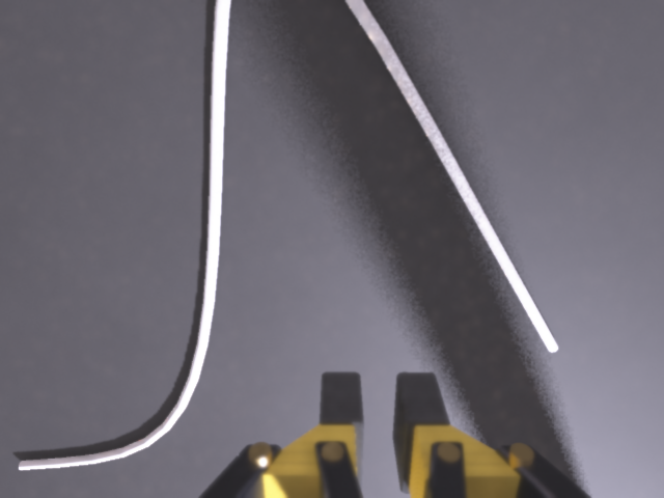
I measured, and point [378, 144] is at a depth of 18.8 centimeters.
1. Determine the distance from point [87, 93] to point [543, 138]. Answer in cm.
Around 18.6 centimeters
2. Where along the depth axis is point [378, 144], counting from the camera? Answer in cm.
18.8 centimeters
